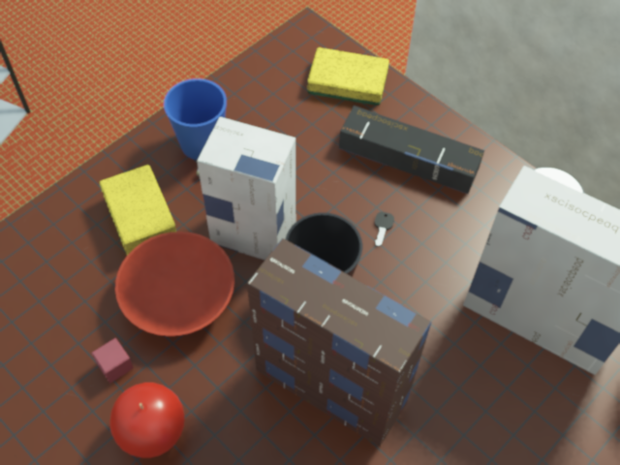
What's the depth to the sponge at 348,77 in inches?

44.2 inches

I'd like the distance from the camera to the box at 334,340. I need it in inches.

29.1 inches

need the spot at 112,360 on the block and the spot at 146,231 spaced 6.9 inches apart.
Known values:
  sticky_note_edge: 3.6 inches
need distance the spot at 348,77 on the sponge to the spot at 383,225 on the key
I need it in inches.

8.9 inches

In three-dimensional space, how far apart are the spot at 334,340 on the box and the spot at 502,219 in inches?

8.2 inches

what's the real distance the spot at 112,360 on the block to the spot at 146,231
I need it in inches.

6.4 inches

